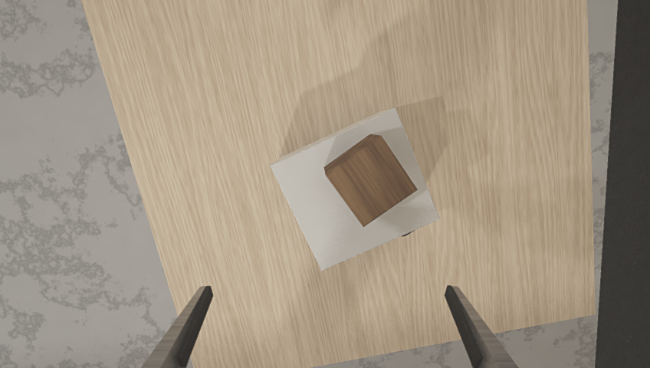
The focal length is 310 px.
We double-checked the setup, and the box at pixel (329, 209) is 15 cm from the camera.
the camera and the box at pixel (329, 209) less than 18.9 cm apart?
yes
